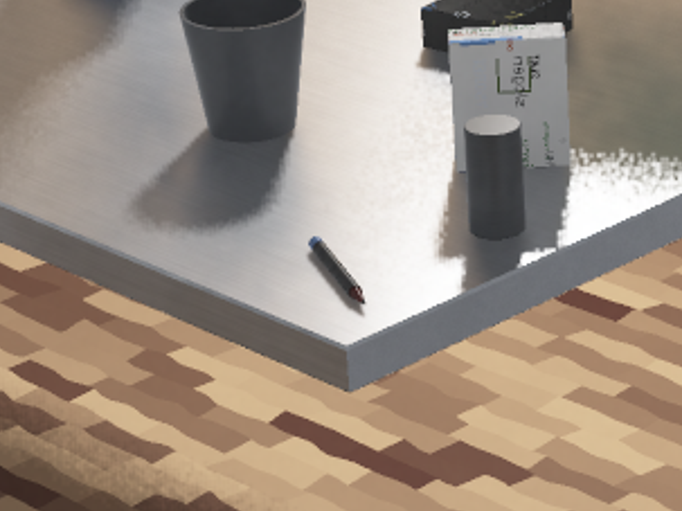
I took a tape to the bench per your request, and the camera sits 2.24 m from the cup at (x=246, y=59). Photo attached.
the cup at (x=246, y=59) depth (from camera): 2.24 m.
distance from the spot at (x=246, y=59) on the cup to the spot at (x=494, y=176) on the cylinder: 0.24 m.
